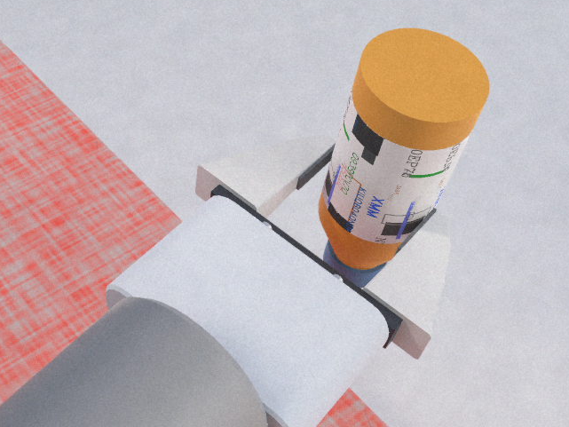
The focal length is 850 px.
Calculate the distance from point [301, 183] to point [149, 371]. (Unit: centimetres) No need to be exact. 12
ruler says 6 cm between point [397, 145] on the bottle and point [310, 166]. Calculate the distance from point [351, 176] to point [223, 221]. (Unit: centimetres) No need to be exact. 6
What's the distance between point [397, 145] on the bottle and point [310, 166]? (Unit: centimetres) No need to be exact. 6
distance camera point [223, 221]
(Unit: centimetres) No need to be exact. 34
